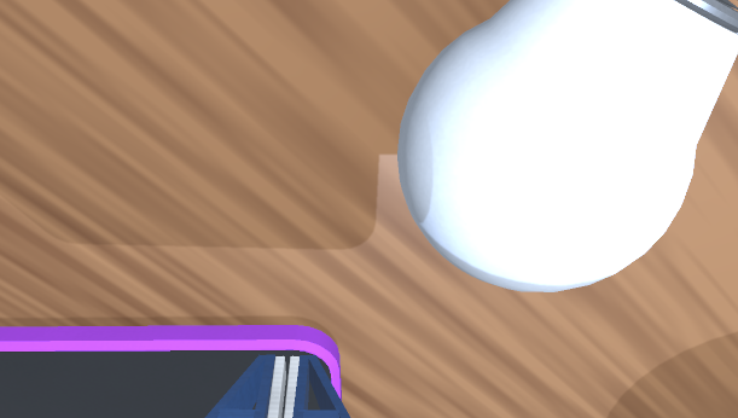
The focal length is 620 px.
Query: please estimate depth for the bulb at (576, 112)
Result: About 8 cm
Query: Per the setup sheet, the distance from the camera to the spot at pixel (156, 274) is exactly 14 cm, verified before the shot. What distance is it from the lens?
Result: 14 cm
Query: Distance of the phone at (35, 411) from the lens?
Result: About 15.4 cm
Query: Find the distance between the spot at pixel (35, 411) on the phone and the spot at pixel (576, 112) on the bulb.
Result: About 15 cm
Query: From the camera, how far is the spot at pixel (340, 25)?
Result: About 11 cm
